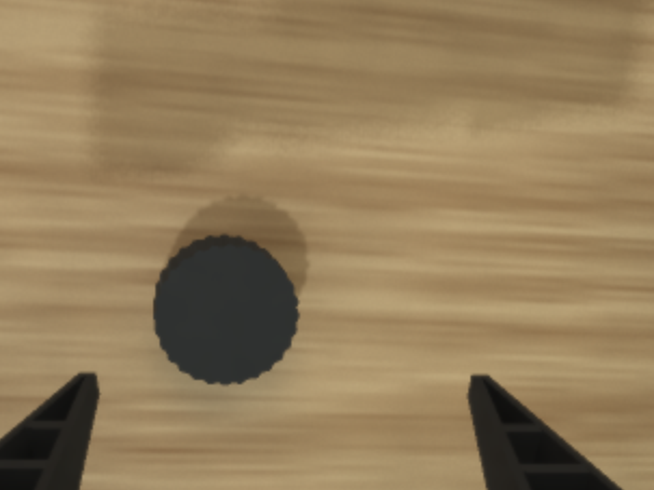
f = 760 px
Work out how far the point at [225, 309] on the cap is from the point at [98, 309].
A string stretched from the point at [225, 309] on the cap to the point at [98, 309] would measure 3.5 centimetres.

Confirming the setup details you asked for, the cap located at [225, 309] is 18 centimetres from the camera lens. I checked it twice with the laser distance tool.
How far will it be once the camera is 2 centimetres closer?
It works out to 16 centimetres.

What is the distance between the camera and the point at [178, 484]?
The point at [178, 484] sits 20.1 centimetres from the camera.

